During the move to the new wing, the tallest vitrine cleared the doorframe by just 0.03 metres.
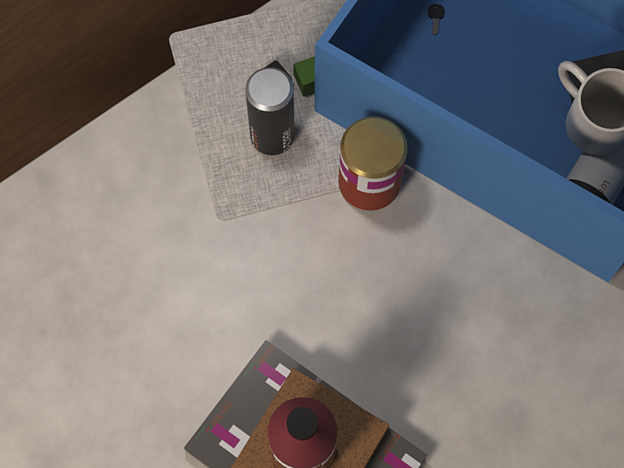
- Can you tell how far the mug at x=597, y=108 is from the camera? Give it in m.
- 1.46 metres
